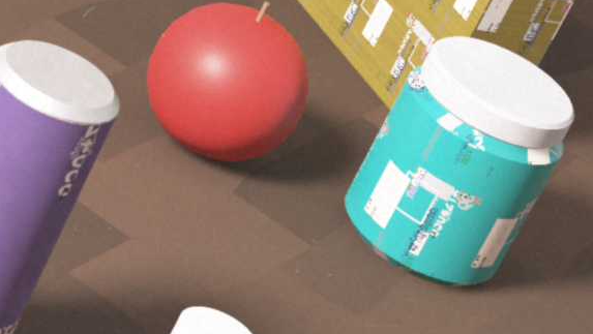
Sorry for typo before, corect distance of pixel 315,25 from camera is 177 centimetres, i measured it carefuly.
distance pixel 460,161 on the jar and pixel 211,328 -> 26 centimetres
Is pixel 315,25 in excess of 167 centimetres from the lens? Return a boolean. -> true
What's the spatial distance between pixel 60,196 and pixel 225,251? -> 26 centimetres
